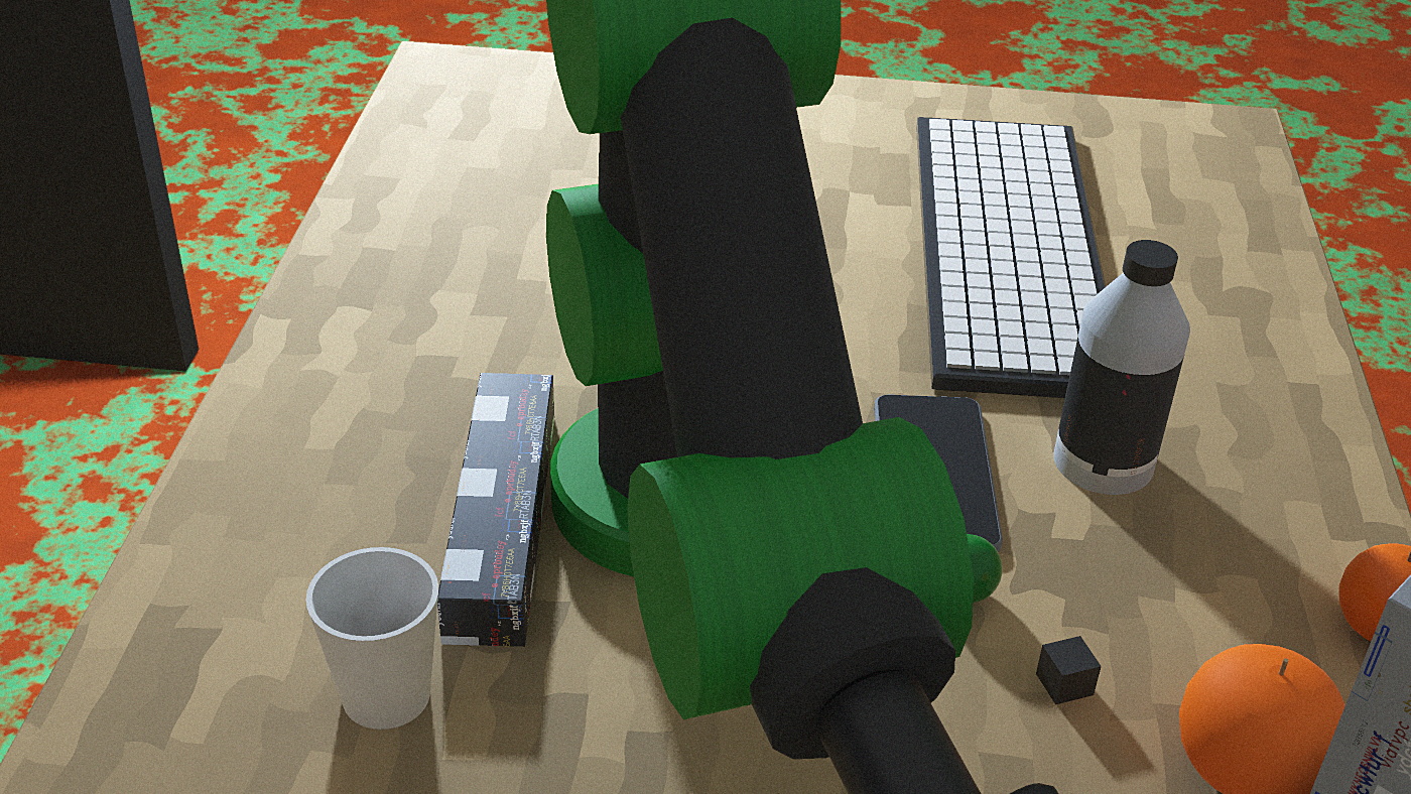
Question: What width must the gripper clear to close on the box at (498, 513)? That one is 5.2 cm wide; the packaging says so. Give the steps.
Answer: True span = 5.2 cm (from the question)
No estimate is needed, so the answer is 5.2 cm.
